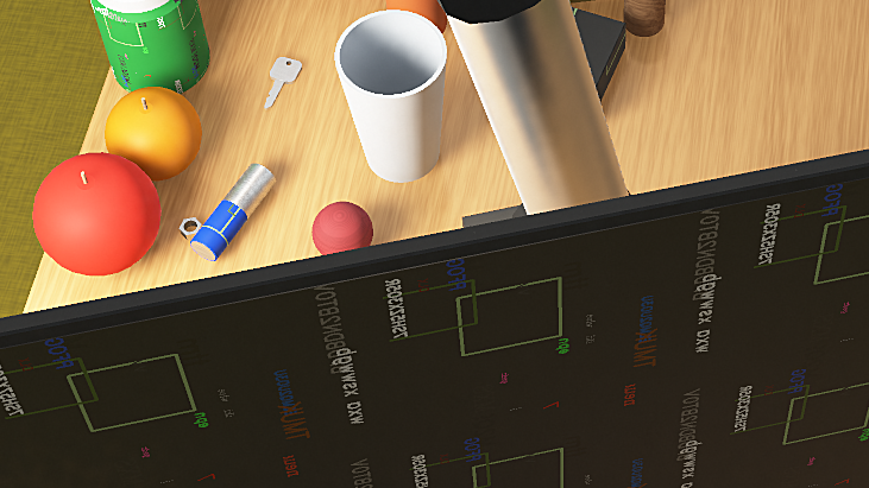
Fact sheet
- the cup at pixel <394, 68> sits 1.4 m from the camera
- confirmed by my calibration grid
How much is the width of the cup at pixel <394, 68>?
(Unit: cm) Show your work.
Depth ≈ 140.0 cm (as stated)
Opposite edges: (350, 110), (444, 79)
Span in pixels = √((444 - 350)² + (110 - 79)²) = 99 px
Focal length ≈ 1980 px
True span = depth × span in pixels / focal length = 140.0 × 99 / 1980 = 7.0 cm
